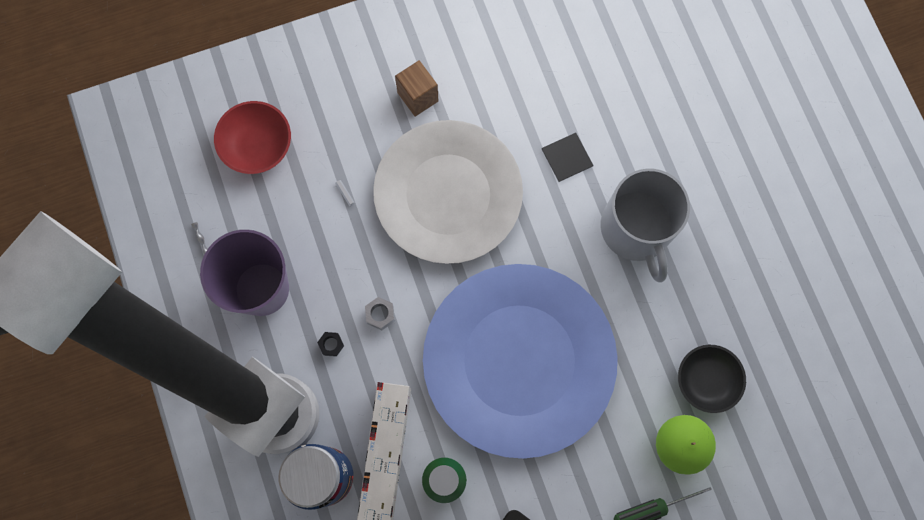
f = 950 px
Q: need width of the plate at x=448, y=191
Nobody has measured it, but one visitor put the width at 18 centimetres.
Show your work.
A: Distance from the camera ≈ 113.1 cm
Endpoints: (373, 191), (522, 191)
Span in pixels = 522 − 373 = 149 px
Real span = distance from the camera × span in pixels ÷ focal length = 113.1 × 149 ÷ 950 = 17.7 cm
